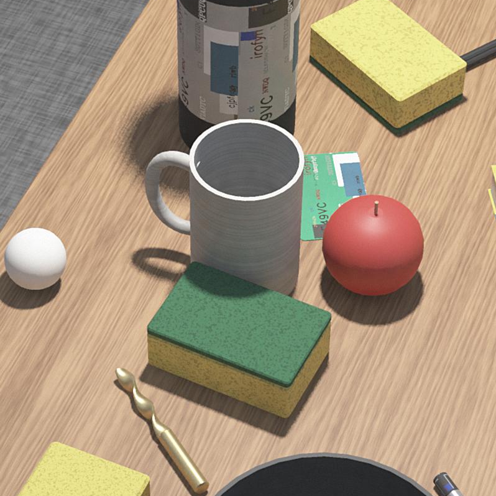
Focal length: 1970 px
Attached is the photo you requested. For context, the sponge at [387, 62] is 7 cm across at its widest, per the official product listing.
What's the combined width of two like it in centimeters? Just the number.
14
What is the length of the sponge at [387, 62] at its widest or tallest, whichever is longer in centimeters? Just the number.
10
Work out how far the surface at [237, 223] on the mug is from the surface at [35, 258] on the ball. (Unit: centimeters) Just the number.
13
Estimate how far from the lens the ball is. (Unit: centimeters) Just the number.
123
